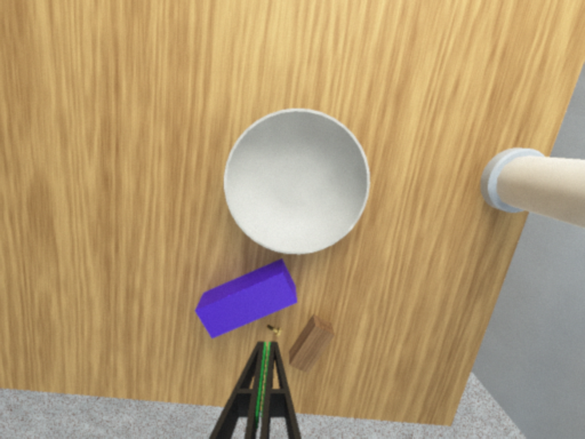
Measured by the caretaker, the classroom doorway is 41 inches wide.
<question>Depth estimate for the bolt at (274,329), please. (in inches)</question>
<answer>18.6</answer>
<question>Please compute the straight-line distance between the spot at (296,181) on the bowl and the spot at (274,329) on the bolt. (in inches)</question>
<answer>9.3</answer>
